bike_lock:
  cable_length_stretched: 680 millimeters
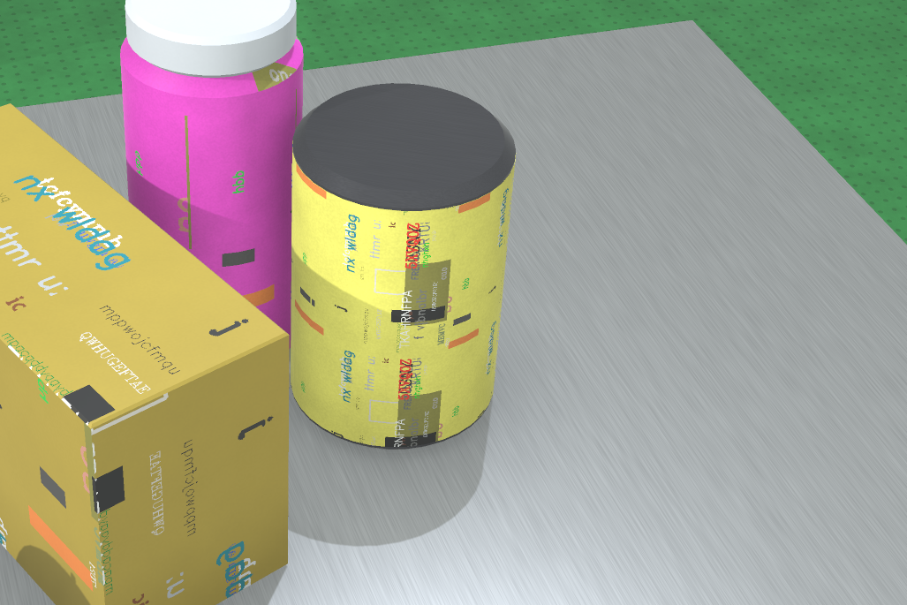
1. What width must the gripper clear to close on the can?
72 millimeters
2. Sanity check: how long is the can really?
126 millimeters
